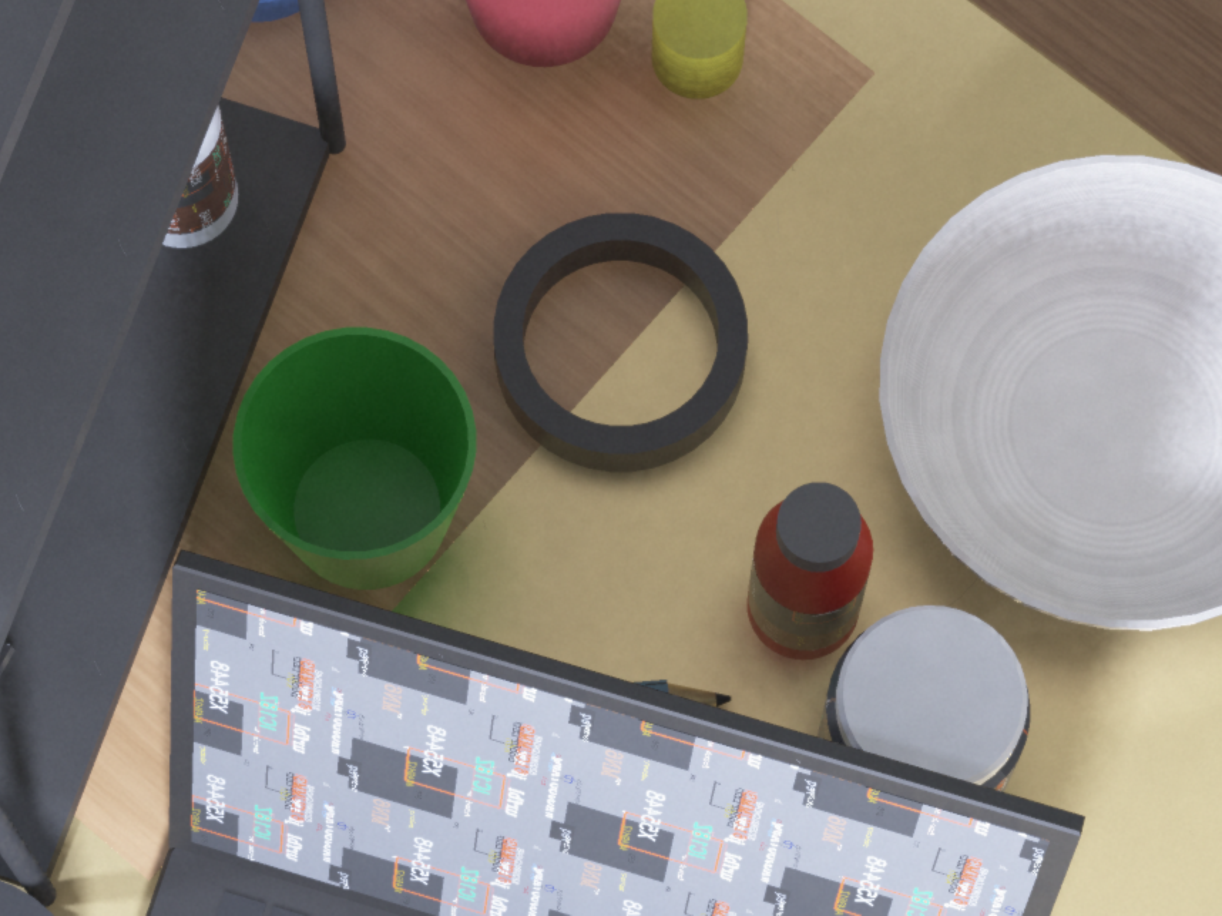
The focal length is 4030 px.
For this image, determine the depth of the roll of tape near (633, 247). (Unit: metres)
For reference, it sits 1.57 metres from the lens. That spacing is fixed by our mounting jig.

The depth is 1.57 metres.

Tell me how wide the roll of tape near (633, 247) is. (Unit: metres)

0.1 metres

